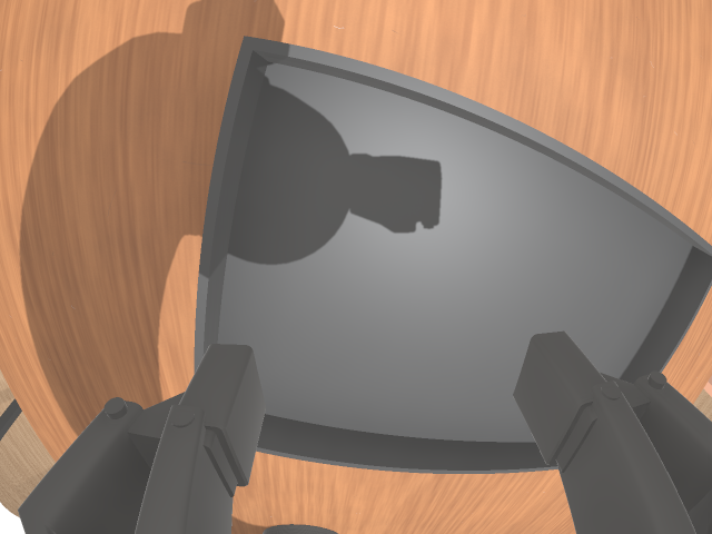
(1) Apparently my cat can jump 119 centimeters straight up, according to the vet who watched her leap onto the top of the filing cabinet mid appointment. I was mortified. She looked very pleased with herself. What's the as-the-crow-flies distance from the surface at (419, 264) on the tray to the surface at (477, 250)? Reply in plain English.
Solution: About 3 centimeters, straight-line.
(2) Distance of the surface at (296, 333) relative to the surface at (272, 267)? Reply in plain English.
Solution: Somewhere around 3.9 centimeters.
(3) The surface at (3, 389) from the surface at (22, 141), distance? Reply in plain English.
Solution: Around 212.9 centimeters.
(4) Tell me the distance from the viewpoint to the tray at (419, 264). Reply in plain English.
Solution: 16.7 centimeters or so.
